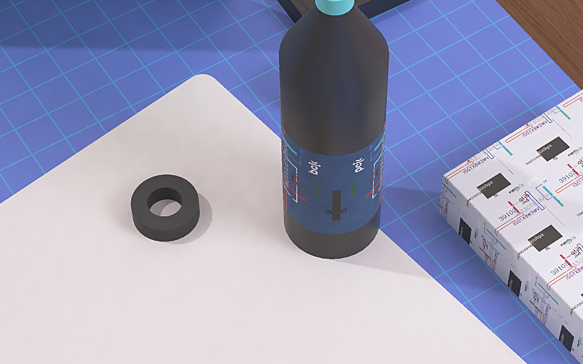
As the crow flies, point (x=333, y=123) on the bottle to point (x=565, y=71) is 1.21 m.
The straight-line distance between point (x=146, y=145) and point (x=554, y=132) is 0.38 m.
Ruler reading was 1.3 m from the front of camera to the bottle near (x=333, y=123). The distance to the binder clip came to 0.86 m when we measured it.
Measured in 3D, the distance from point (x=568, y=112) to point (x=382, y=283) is 0.23 m.
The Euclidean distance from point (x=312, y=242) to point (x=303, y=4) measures 0.3 m.
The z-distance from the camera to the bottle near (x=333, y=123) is 1.3 m.
